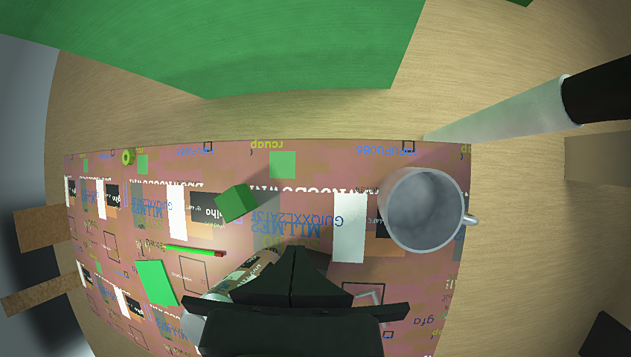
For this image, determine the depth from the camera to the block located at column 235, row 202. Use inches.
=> 10.9 inches
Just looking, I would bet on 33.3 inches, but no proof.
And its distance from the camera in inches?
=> 10.9 inches
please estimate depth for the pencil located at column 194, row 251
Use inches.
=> 13 inches
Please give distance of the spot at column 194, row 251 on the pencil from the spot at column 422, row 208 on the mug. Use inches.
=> 13.4 inches
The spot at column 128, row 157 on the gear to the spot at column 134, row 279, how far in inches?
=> 10.8 inches
